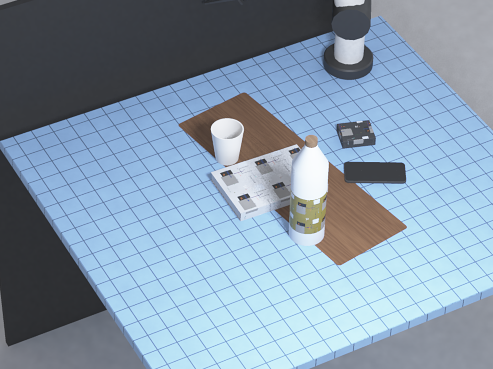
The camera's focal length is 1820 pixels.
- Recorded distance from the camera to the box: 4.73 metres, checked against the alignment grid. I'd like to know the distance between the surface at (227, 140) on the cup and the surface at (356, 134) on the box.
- roughly 0.36 metres
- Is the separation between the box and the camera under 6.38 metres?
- yes
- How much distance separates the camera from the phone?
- roughly 4.65 metres
